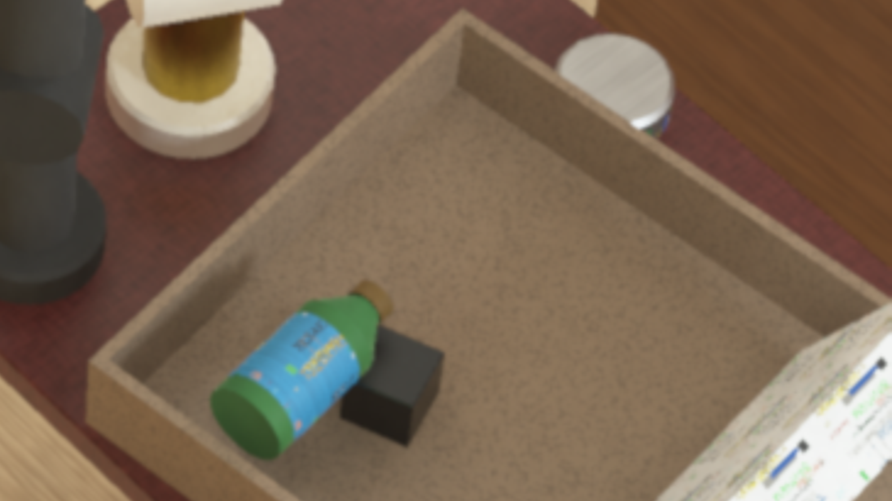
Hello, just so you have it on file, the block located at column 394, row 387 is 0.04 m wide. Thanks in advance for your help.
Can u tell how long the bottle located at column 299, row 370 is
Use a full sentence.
The true length of the bottle located at column 299, row 370, not its pixel size, is 0.12 m.
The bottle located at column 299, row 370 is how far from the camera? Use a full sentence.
The distance between the lens and the bottle located at column 299, row 370 is 2.86 m.
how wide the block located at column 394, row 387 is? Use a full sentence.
The width of the block located at column 394, row 387 is 0.04 m.
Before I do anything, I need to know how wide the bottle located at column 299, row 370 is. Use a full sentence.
The span of the bottle located at column 299, row 370 from edge to edge is 0.05 m.
